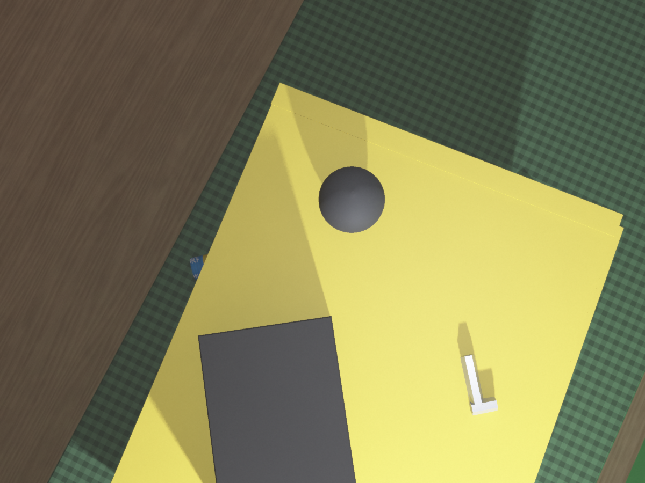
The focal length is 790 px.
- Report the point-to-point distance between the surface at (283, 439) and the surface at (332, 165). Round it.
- roughly 19 cm
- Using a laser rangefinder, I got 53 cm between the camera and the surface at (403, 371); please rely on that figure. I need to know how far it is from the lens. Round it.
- 53 cm
